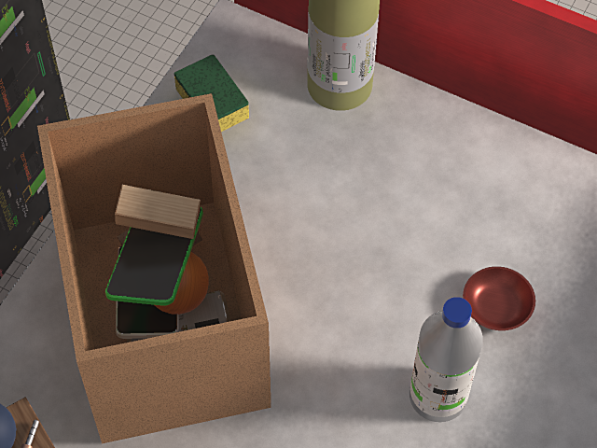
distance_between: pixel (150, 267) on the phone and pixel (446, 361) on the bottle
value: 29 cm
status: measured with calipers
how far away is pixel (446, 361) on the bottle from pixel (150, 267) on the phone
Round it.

29 cm

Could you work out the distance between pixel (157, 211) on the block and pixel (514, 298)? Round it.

approximately 39 cm

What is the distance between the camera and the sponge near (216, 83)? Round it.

approximately 154 cm

